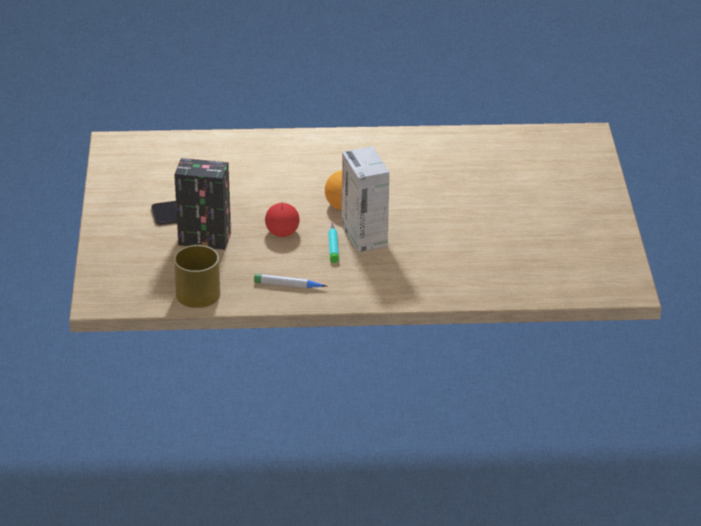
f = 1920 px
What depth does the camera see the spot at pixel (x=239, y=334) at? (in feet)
15.3

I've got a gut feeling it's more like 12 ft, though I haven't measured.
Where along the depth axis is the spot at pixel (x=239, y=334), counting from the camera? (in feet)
15.3

